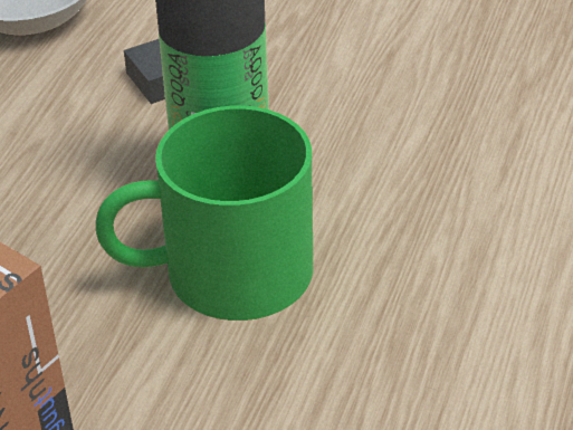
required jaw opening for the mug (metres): 0.114
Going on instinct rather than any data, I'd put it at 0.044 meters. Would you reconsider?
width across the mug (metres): 0.114
